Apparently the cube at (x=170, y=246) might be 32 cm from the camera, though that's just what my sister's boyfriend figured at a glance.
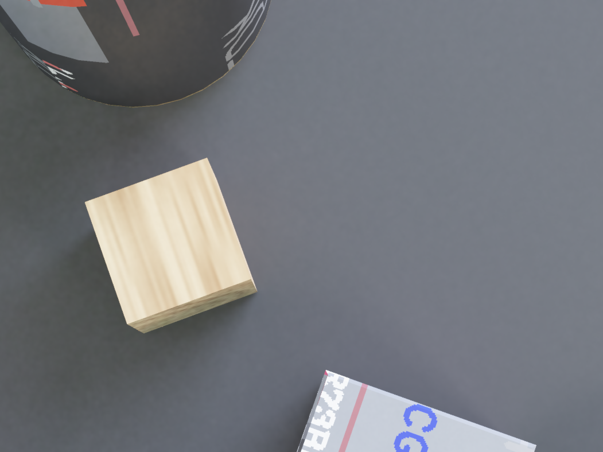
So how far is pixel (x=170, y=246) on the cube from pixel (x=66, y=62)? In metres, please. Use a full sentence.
As the crow flies, pixel (x=170, y=246) on the cube to pixel (x=66, y=62) is 0.045 m.

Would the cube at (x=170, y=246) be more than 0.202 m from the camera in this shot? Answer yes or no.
Yes

